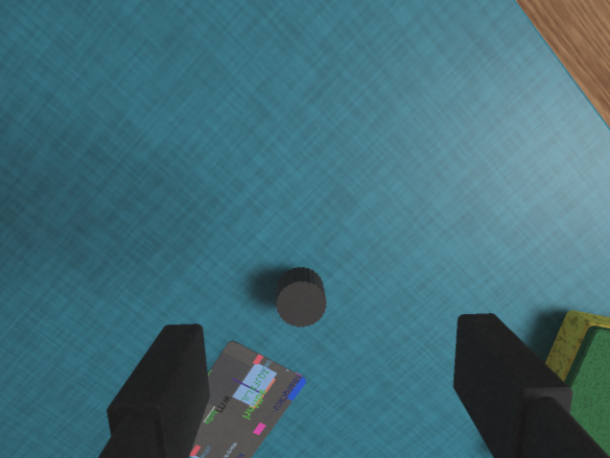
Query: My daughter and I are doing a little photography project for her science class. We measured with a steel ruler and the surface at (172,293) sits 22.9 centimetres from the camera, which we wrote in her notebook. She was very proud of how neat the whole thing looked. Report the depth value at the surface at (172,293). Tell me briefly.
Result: Depth: 22.9 centimetres.
